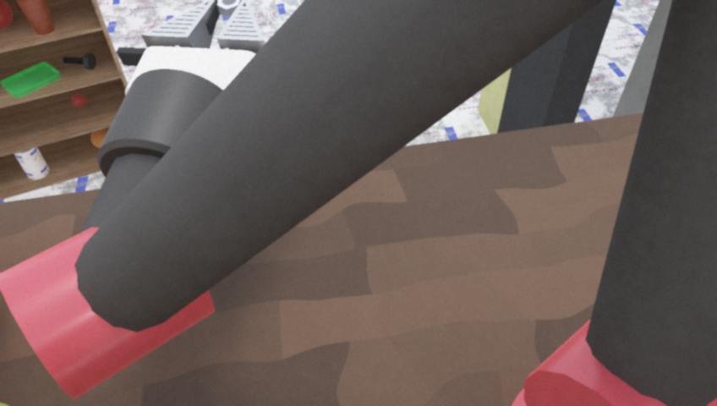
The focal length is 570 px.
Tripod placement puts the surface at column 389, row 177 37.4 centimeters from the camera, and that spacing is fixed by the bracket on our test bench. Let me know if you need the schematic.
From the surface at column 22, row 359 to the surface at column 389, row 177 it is 23 centimeters.
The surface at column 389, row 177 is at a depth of 37.4 centimeters.
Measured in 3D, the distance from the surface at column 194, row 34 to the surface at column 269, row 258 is 12.9 centimeters.
